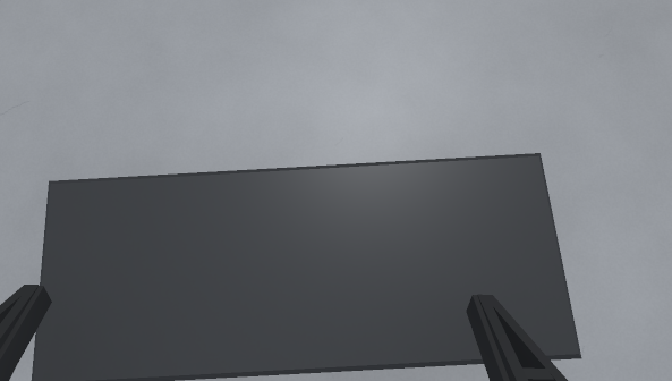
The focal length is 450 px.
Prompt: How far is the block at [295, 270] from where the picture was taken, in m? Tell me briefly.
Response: The camera is 0.122 m from the block at [295, 270].

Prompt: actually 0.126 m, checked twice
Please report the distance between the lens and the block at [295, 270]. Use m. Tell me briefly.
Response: That's 0.126 m.

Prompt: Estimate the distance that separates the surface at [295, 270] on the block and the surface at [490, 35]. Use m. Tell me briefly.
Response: It comes to 0.13 m.

